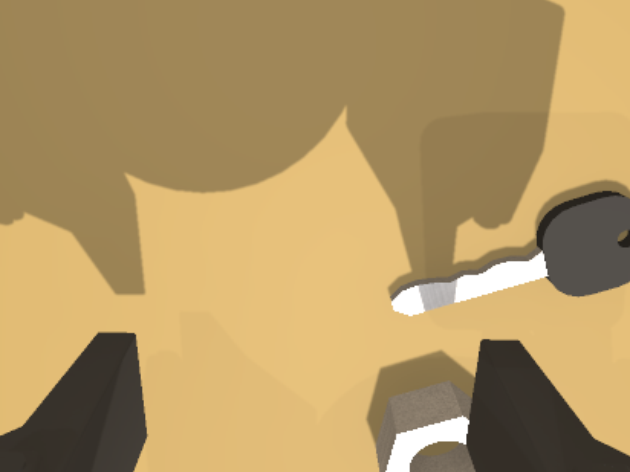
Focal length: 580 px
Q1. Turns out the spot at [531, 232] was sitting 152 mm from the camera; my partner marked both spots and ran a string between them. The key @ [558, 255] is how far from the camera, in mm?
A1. approximately 149 mm

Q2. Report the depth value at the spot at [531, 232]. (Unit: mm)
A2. 152 mm

